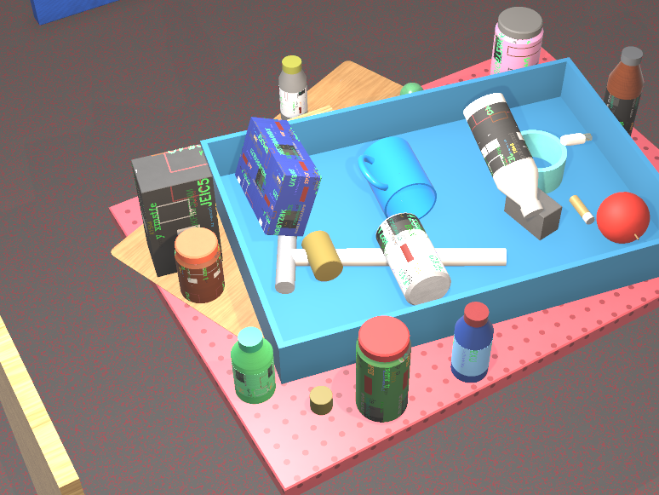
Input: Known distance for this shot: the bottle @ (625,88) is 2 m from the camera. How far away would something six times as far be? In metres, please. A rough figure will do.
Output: That comes to 12 m.
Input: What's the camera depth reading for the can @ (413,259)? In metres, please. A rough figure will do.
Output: 1.8 m from the camera.
